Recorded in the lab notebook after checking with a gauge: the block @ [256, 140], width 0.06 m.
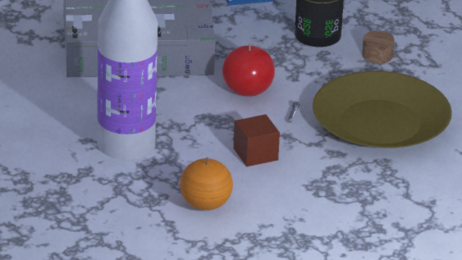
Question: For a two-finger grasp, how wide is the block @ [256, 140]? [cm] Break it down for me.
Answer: Physical span: about 6.0 cm (your figure)
There's nothing to calculate: the width is 6.0 cm.
